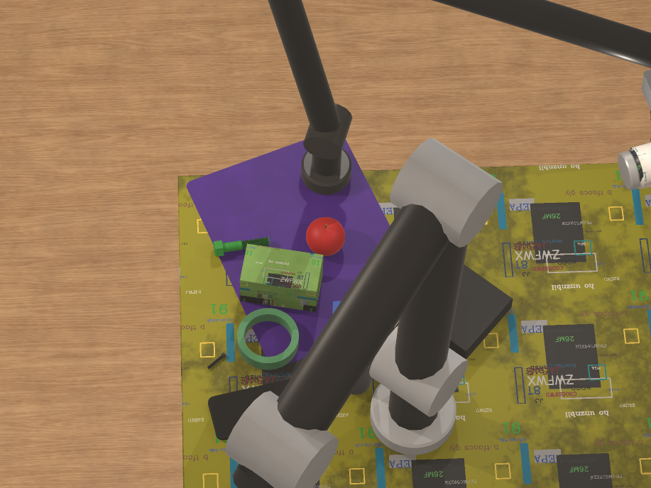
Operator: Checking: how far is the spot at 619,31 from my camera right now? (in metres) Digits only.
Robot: 3.25
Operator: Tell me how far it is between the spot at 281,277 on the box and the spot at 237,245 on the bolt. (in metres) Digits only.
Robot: 0.12
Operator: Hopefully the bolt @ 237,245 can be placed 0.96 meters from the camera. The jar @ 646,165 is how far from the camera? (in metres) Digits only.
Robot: 3.48
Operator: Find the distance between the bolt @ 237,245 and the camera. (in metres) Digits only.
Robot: 3.74
